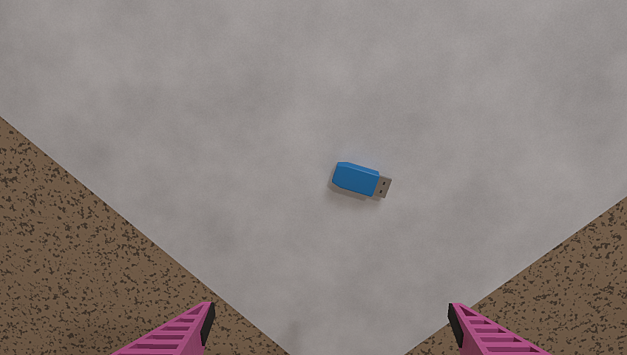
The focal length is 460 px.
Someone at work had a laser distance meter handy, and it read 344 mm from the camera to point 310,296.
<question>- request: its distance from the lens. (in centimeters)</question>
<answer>34.4 cm</answer>
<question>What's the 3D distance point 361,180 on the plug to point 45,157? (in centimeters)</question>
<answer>21.9 cm</answer>
